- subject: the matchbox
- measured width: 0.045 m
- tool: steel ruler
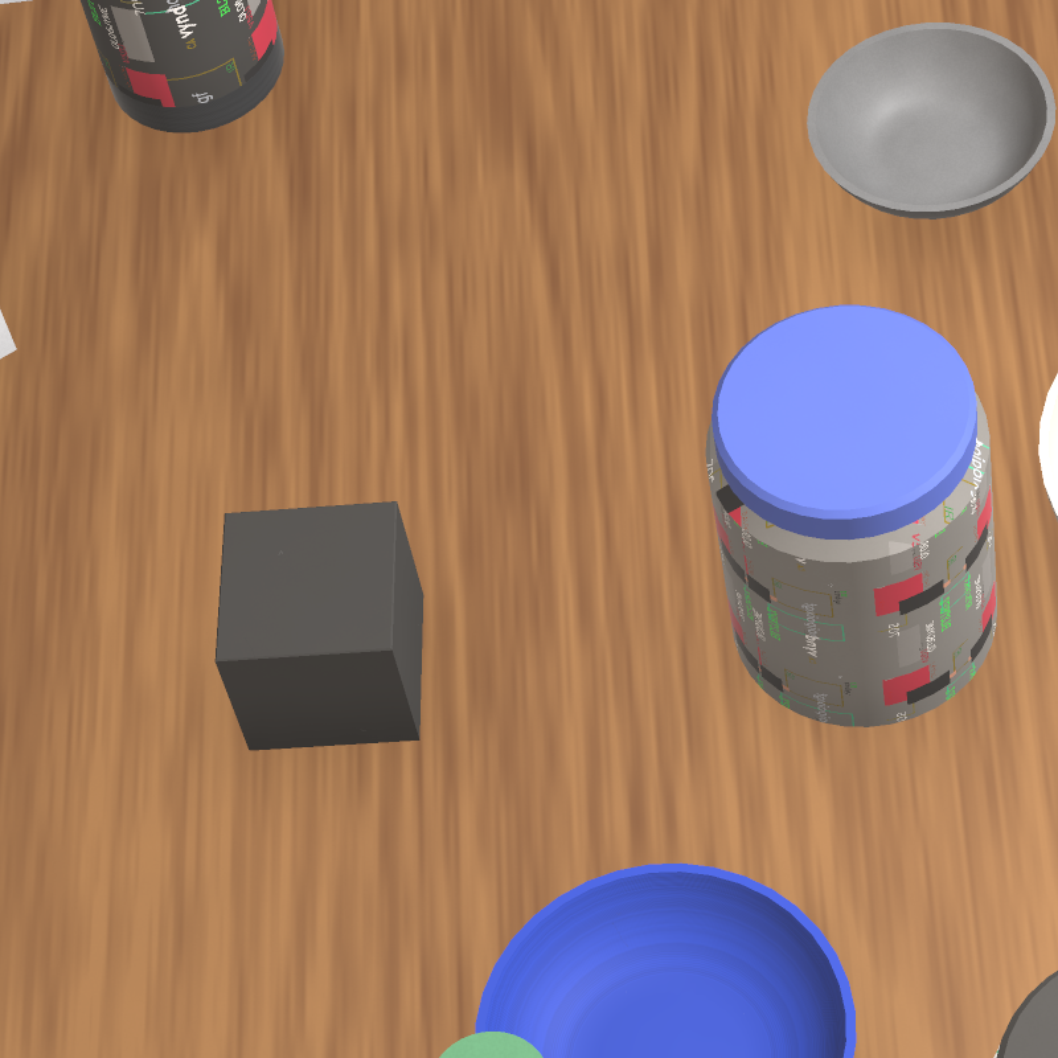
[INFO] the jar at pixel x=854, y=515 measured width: 0.084 m
